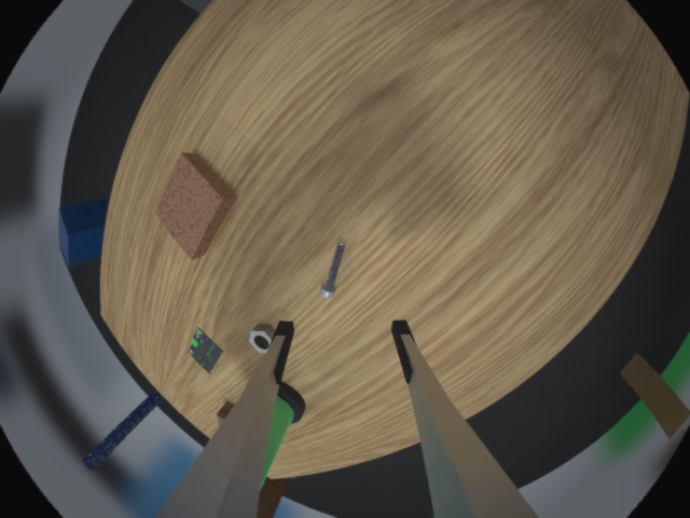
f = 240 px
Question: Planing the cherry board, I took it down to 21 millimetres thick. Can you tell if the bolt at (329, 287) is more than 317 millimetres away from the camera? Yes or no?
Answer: no

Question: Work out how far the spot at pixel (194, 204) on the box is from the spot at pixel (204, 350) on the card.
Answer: around 234 millimetres

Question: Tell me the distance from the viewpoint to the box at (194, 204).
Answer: around 214 millimetres

